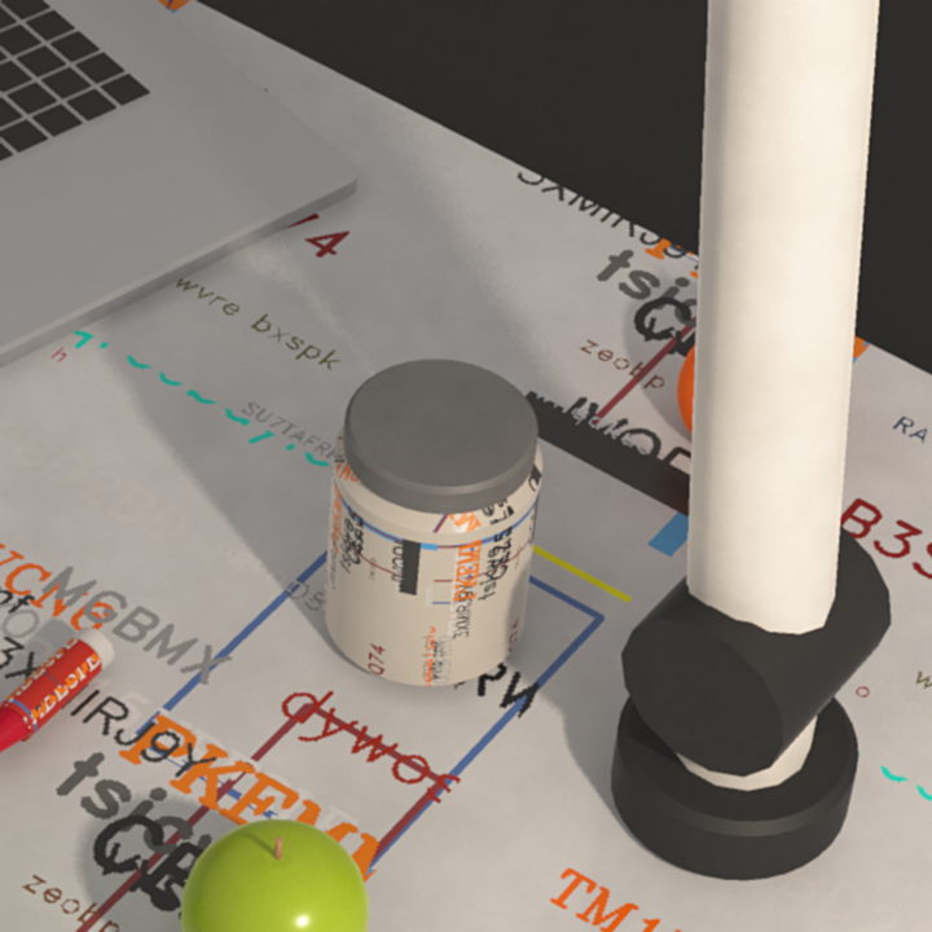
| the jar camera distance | 1.45 metres |
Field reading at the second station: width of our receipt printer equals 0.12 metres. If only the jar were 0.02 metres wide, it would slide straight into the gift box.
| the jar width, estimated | 0.08 metres |
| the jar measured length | 0.13 metres |
